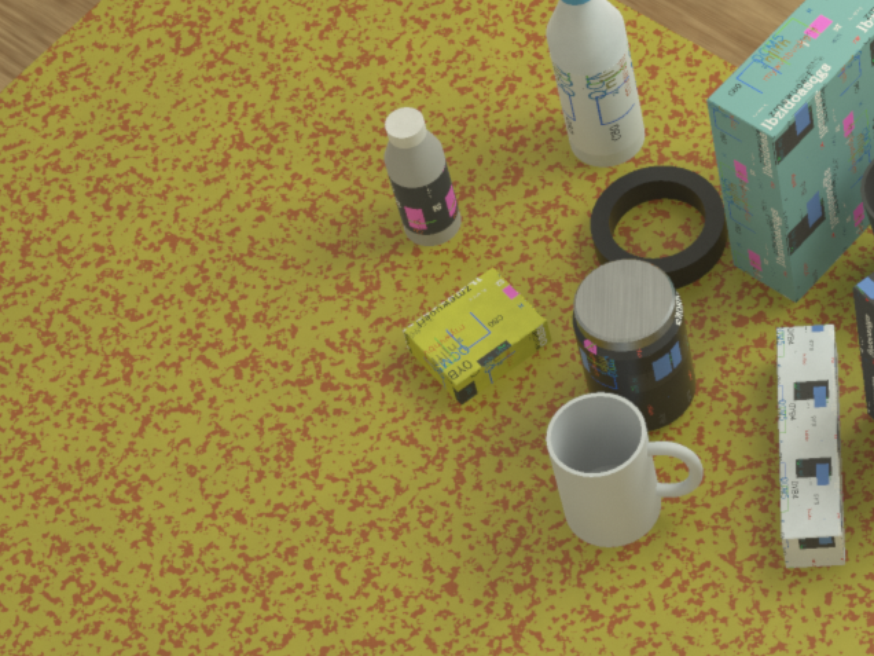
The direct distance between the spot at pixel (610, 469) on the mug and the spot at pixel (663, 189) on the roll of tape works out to 0.26 m.
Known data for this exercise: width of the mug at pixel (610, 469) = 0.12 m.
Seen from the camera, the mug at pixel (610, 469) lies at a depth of 2.71 m.
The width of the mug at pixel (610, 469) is 0.12 m.
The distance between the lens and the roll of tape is 2.86 m.
